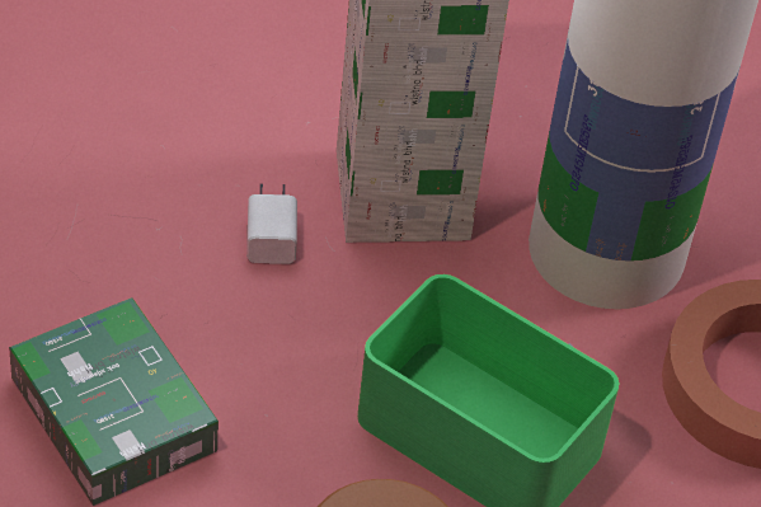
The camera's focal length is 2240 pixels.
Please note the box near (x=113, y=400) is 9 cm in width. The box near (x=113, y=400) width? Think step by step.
Physical size = 9.0 cm (your figure)
No estimate is needed, so the answer is 9.0 cm.
